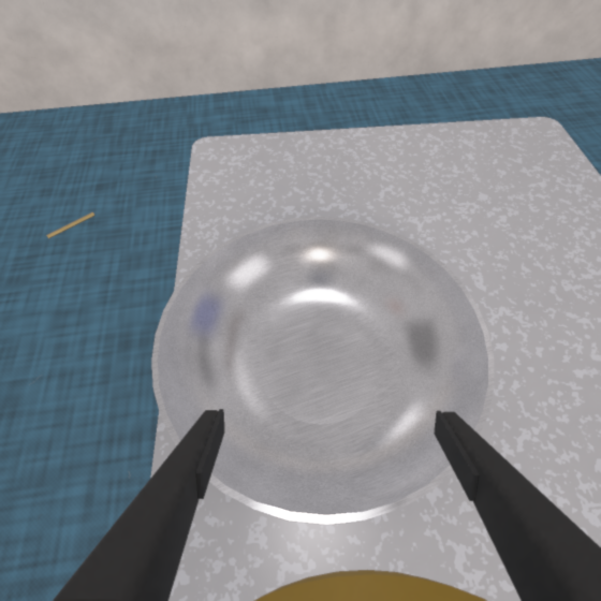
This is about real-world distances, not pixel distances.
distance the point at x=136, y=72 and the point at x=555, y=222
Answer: 0.567 metres
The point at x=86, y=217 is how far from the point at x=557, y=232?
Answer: 0.392 metres
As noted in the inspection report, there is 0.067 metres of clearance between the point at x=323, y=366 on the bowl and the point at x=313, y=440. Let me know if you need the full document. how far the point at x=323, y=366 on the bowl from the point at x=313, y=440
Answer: 0.067 metres
